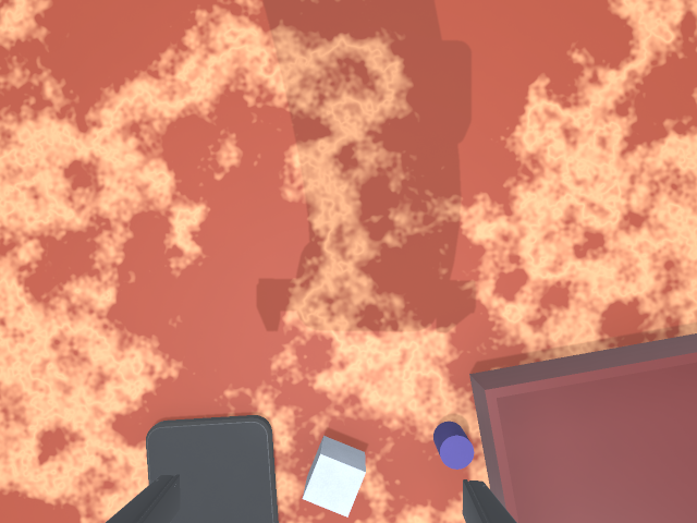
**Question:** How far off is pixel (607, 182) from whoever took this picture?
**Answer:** 272 mm

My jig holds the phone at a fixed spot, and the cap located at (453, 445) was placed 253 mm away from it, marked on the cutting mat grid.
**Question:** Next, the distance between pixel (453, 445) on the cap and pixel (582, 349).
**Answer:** 92 mm

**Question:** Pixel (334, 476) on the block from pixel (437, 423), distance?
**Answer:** 65 mm

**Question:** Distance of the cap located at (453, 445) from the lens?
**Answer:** 253 mm

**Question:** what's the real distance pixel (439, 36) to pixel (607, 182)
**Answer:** 125 mm

